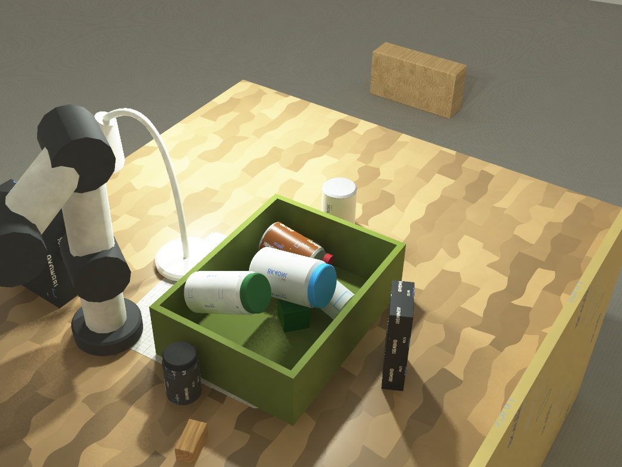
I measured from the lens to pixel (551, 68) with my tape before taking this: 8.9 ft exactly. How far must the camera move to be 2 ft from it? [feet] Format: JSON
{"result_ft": 6.9}
